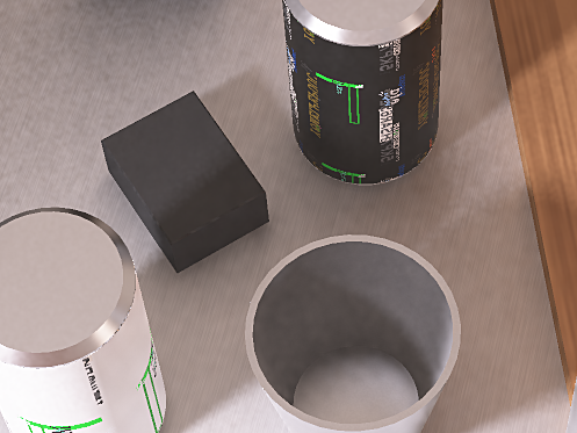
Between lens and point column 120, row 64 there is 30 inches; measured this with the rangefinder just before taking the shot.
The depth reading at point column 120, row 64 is 30 inches.
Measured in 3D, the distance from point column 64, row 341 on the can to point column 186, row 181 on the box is 5 inches.
